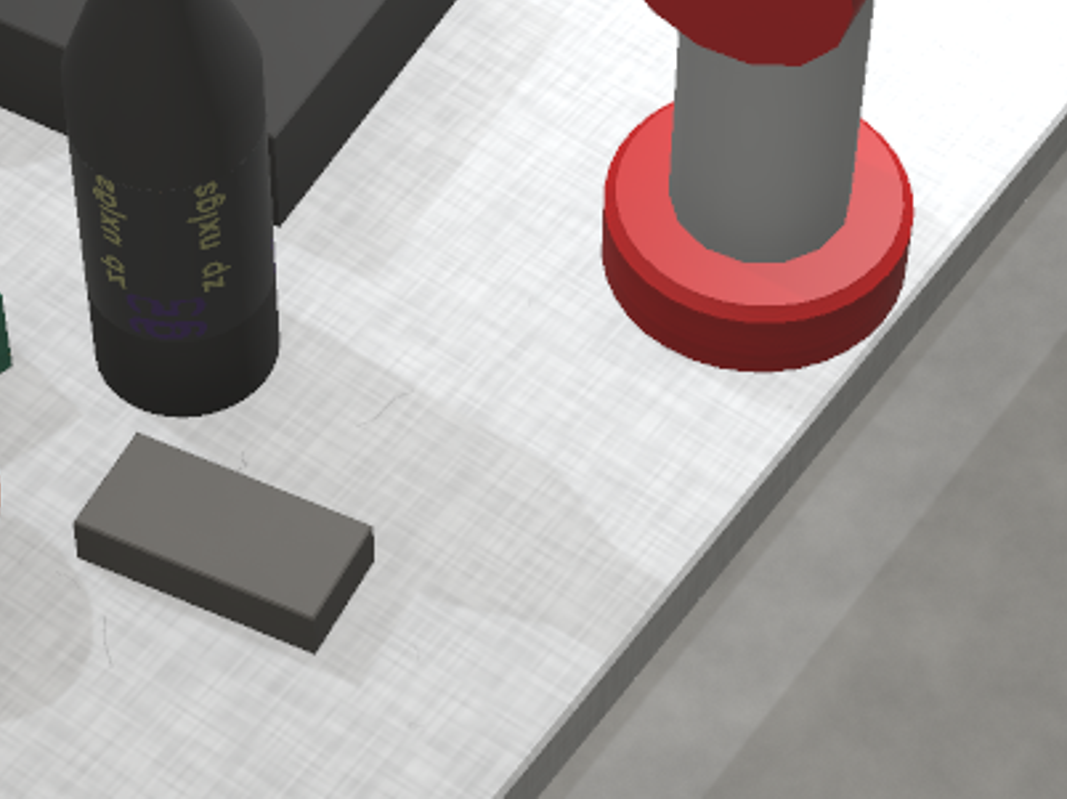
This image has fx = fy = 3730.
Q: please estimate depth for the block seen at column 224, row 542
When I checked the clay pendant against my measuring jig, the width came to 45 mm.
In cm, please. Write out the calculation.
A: True size: about 4.3 cm
Edges: (196, 606), (249, 478)
Size in the image = sqrt((249 - 196)^2 + (606 - 478)^2) = 139 px
Distance = focal length * true size / size in the image = 3730 * 4.3 / 139 = 115.4 cm
